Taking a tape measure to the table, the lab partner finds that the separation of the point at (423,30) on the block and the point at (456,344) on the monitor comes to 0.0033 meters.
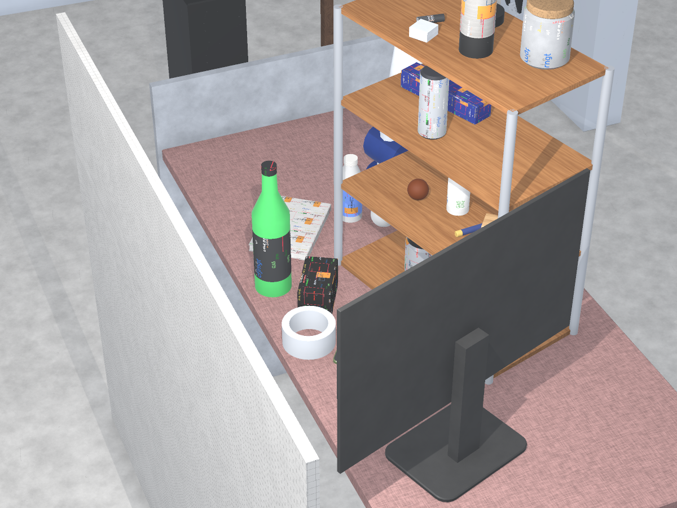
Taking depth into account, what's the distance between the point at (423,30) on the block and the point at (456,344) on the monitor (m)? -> Roughly 0.56 meters. The 0.0033 meters figure must have the wrong number or unit.
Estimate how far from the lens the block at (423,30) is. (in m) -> around 2.46 meters
